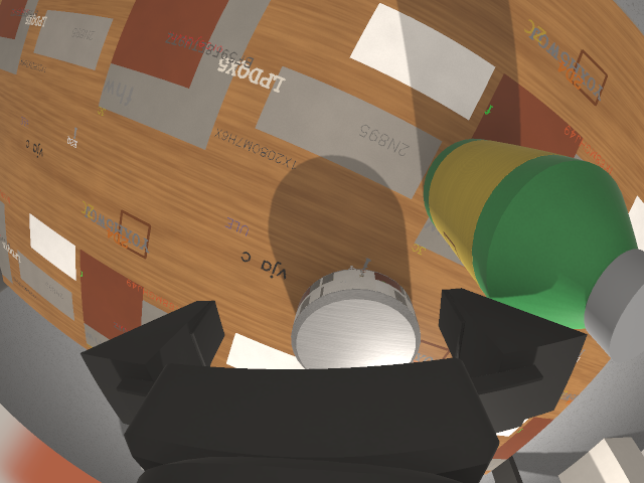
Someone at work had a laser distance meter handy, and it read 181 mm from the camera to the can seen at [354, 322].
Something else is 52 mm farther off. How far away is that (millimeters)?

That would be 233 mm.

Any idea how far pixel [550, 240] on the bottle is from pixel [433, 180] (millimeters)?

It comes to 97 mm.

